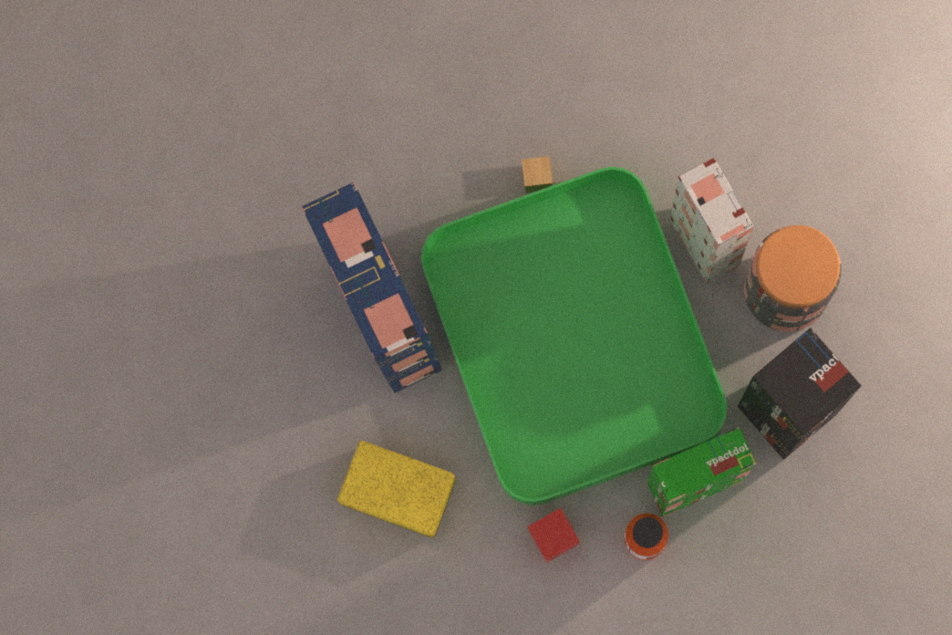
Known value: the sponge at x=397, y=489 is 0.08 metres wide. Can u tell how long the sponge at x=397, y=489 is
0.12 metres end to end.
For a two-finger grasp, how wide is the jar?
0.1 metres
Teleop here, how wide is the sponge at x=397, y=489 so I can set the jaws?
0.08 metres wide.
